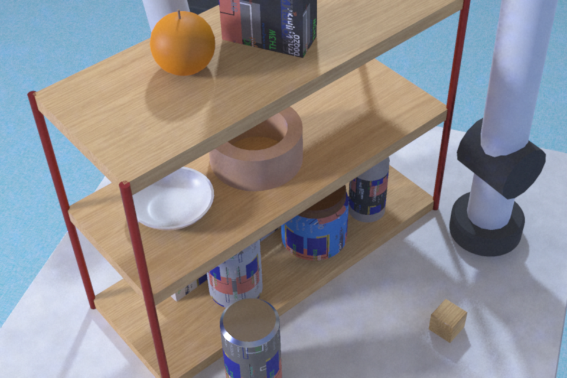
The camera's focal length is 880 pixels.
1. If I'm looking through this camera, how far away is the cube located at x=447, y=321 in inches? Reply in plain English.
About 41.9 inches.
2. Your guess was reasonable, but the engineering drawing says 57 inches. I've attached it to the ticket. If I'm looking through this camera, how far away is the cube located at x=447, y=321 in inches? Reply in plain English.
You said it's 57 inches.
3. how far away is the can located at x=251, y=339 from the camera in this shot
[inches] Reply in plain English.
That's 50.5 inches.
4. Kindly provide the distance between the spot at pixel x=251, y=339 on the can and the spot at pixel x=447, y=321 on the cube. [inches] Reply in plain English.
It comes to 14.1 inches.
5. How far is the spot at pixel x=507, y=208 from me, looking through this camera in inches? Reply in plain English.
That's 61 inches.
